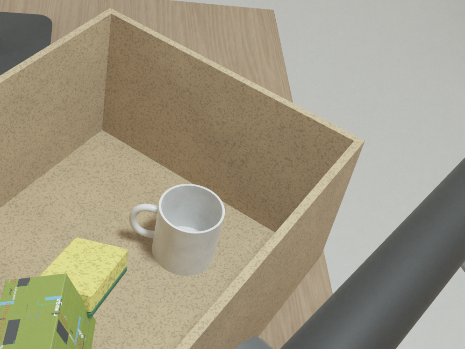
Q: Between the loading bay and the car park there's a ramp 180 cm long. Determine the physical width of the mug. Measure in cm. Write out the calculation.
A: Depth ≈ 105.7 cm
Edges: (152, 251), (221, 201)
Size in the image = sqrt((221 - 152)^2 + (251 - 201)^2) = 85 px
Focal length ≈ 800 px
True size = depth * size in the image / focal length = 105.7 * 85 / 800 = 11.2 cm
